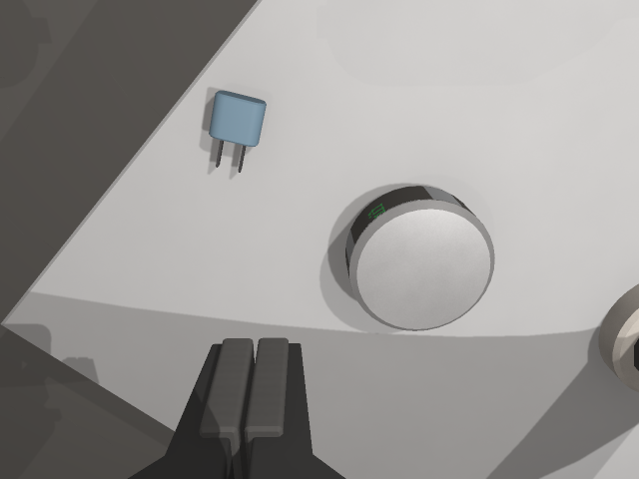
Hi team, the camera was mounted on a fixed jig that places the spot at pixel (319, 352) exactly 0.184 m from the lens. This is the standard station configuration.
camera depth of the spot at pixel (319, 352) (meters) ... 0.184
